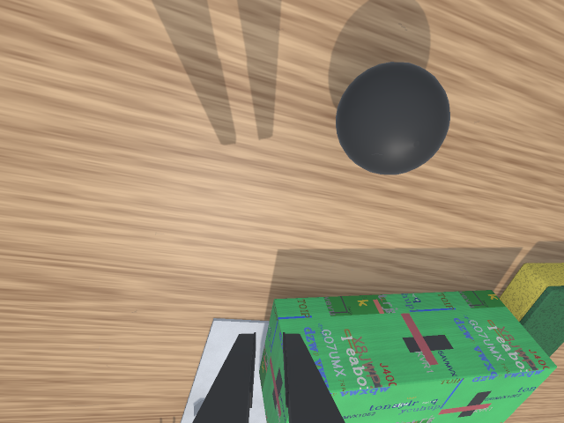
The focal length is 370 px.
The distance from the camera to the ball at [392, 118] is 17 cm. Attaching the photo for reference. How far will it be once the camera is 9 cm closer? 8 cm
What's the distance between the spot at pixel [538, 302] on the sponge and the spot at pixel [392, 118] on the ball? About 26 cm
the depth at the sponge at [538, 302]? About 32.2 cm
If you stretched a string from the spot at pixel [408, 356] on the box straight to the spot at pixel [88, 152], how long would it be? About 25.6 cm
